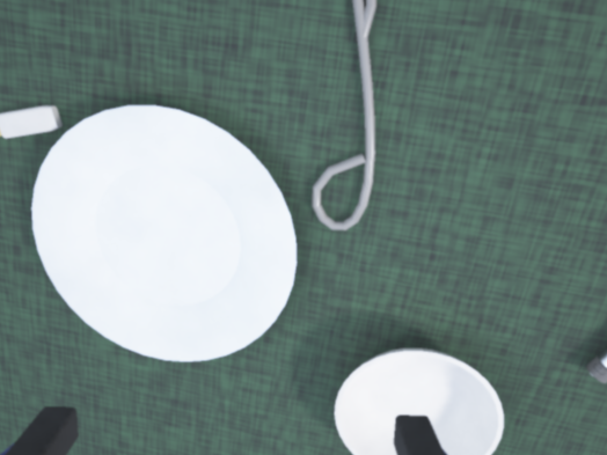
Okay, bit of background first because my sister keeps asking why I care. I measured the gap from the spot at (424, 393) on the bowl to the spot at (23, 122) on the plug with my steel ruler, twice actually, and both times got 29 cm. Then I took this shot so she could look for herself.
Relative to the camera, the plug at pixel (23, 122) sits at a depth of 28.5 cm.
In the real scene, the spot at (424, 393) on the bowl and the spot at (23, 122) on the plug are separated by 29 cm, point to point.
